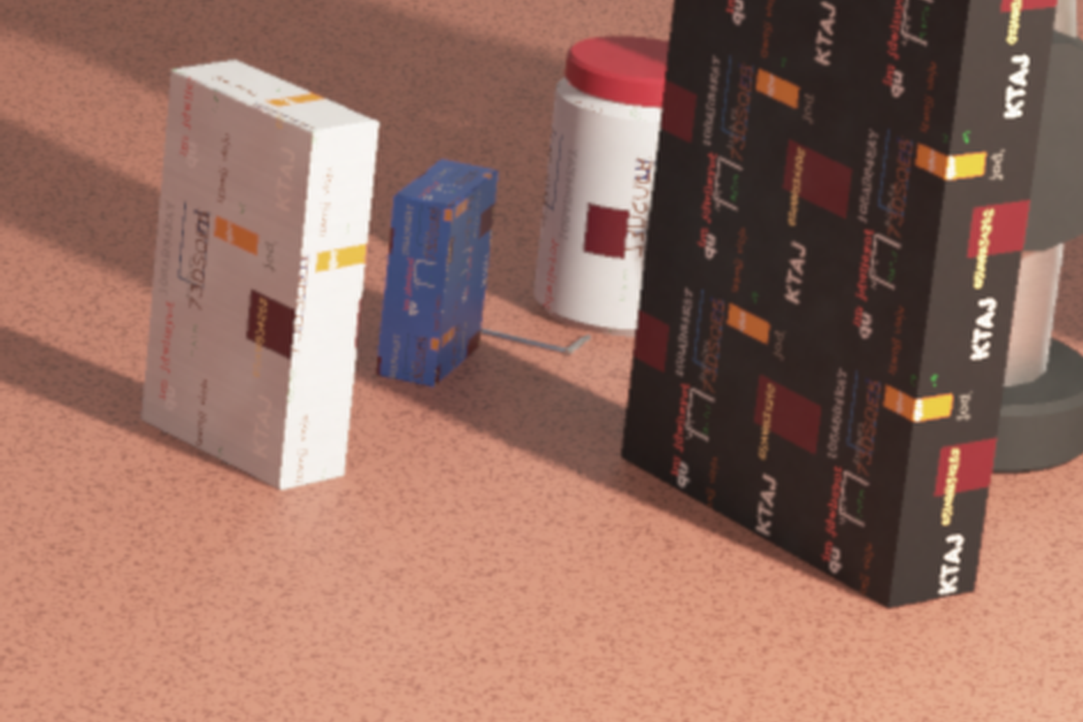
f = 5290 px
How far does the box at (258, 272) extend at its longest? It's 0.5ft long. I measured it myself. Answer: 0.5ft.
